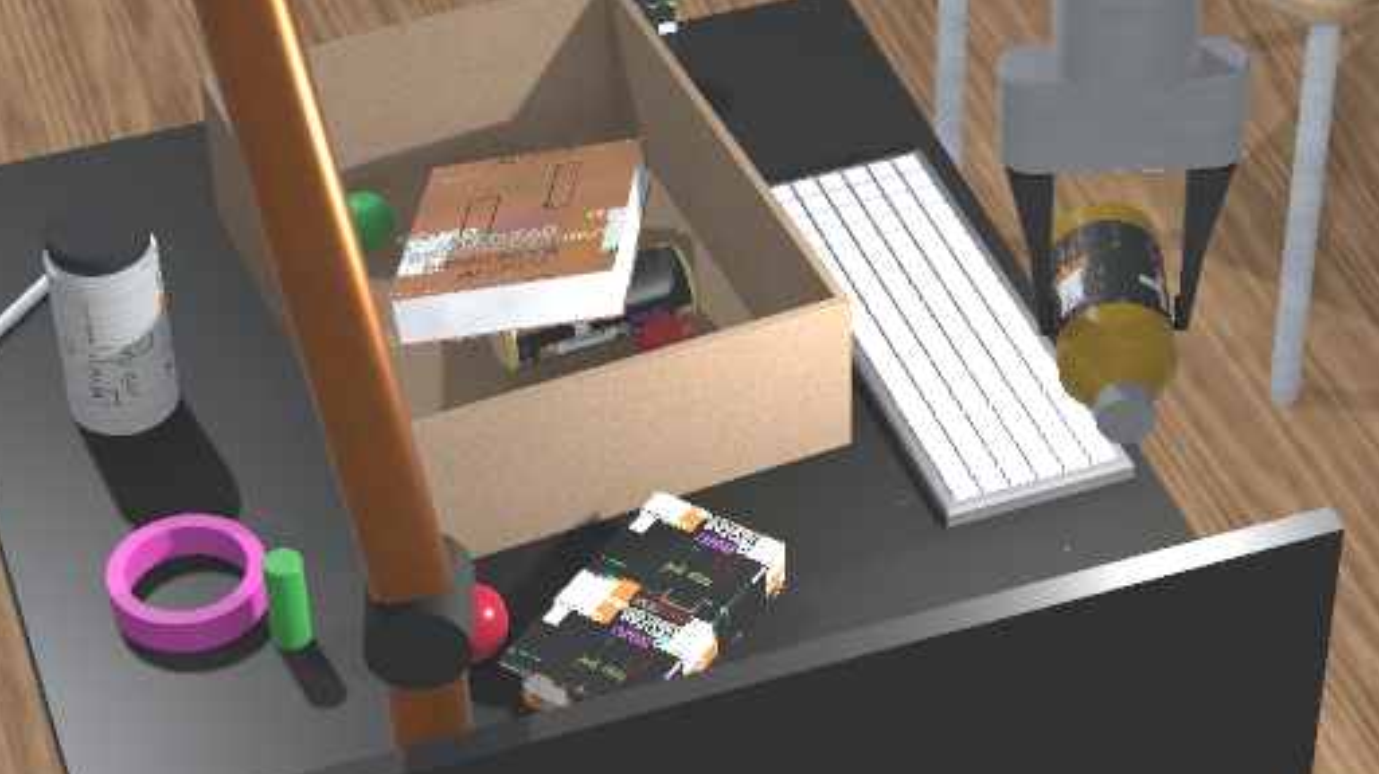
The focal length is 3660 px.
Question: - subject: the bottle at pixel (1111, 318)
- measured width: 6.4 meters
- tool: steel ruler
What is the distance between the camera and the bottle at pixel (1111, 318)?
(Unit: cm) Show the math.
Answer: 6.4 meters can't be right, so I'll go by the picture.
Physical span ≈ 6.0 cm
Edge pixels: (1054, 331), (1171, 314)
Span in pixels = √((1171 - 1054)² + (331 - 314)²) = 118 px
Distance = focal length × physical span / span in pixels = 3660 × 6.0 / 118 = 186.1 cm
